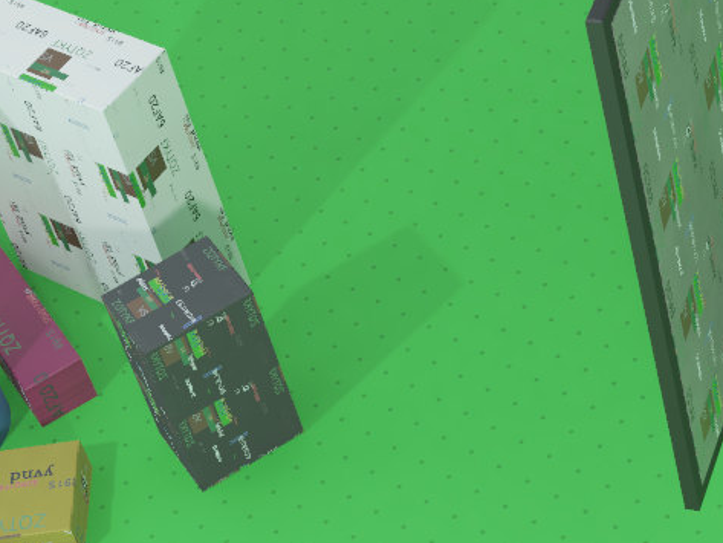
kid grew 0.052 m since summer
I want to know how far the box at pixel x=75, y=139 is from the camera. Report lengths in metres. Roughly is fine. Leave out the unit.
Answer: 1.6
